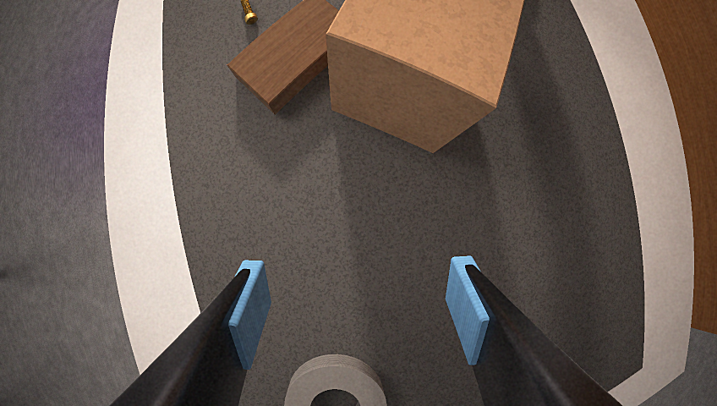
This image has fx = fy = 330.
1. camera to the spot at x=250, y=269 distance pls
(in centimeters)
10.3 centimetres
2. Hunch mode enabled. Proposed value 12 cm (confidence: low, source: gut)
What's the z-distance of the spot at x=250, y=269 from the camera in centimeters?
10.3 centimetres
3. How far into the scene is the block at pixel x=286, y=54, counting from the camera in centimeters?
18.8 centimetres
